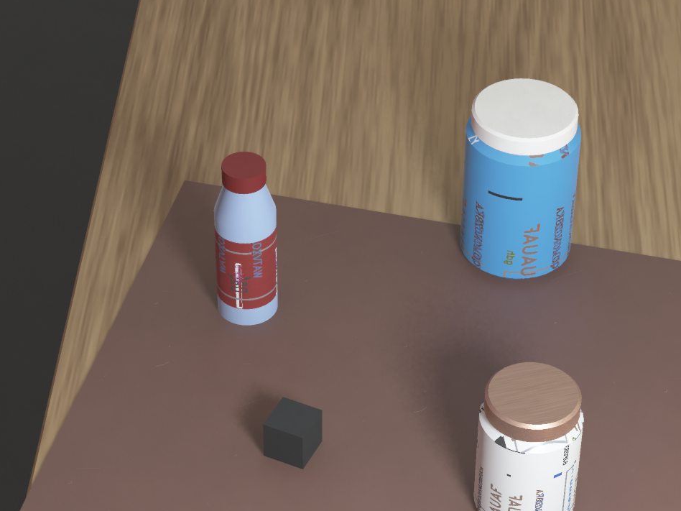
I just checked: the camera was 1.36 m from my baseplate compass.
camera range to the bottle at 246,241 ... 1.46 m
